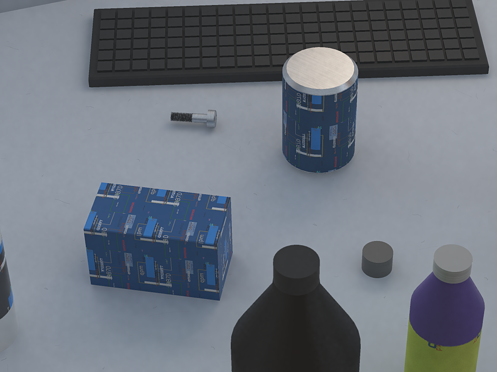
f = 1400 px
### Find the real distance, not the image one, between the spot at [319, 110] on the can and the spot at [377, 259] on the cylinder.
0.16 m

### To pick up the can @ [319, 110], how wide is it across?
0.07 m

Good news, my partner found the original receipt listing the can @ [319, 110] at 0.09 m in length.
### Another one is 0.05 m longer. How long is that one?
0.14 m

